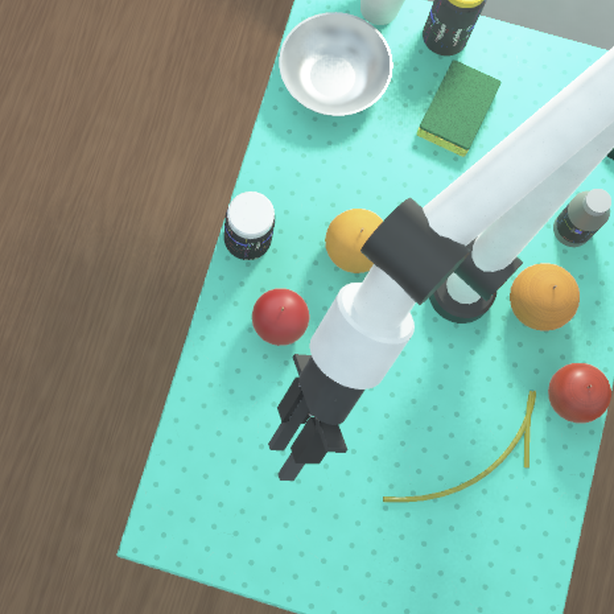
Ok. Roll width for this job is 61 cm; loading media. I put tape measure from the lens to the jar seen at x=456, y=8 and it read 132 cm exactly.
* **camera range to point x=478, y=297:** 130 cm
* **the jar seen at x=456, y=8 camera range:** 132 cm
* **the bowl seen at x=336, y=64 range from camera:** 141 cm
